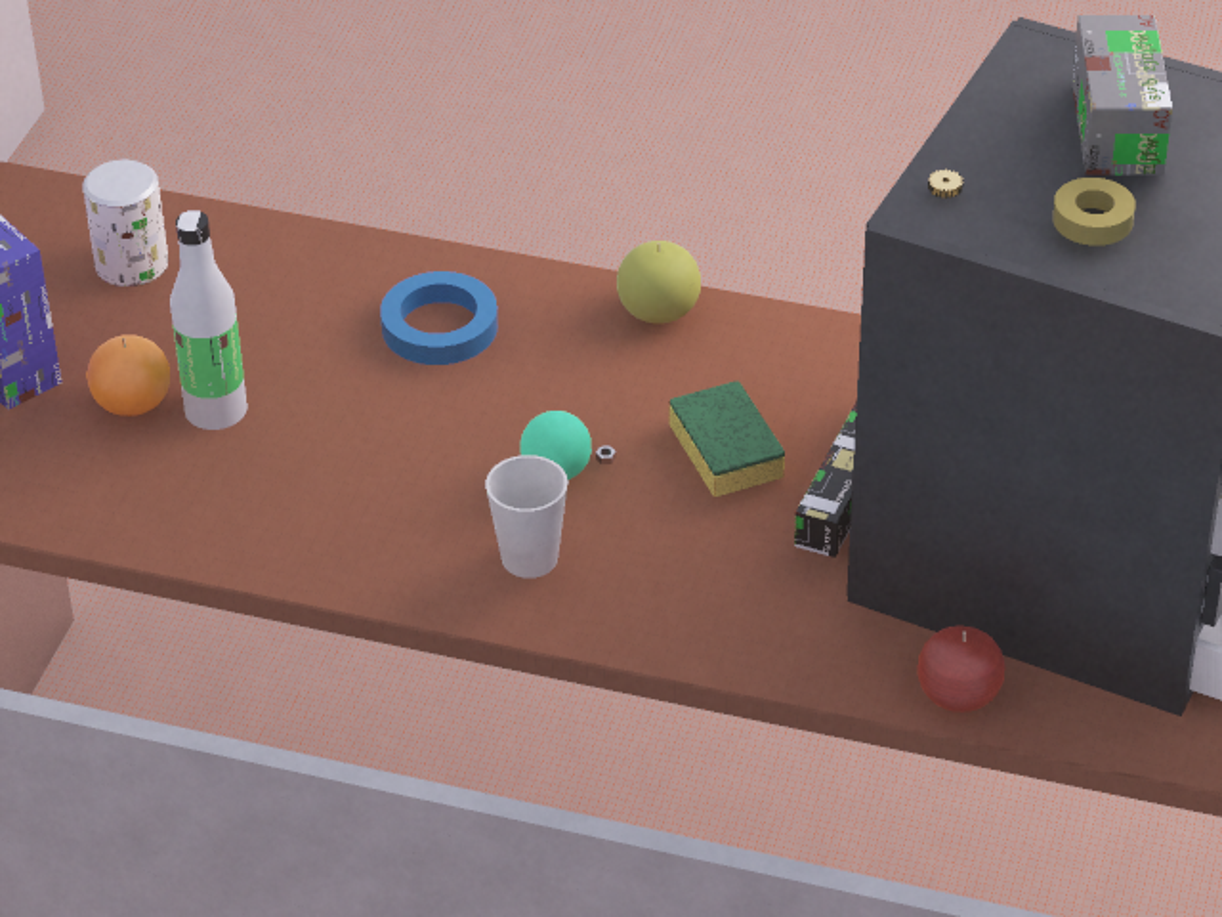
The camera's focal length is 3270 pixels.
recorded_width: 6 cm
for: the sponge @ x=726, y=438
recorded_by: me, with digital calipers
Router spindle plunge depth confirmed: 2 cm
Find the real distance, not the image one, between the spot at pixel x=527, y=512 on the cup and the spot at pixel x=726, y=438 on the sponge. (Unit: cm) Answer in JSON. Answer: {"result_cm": 19}
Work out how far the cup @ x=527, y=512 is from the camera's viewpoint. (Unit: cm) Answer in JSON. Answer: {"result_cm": 220}
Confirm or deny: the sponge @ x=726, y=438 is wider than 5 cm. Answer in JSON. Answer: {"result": true}
